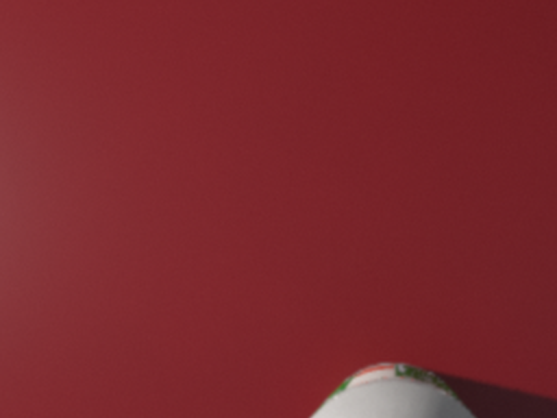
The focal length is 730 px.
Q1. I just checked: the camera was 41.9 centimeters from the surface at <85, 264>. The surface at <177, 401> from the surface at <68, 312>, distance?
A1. ~7.8 centimeters

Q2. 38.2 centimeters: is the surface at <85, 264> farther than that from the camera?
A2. Yep

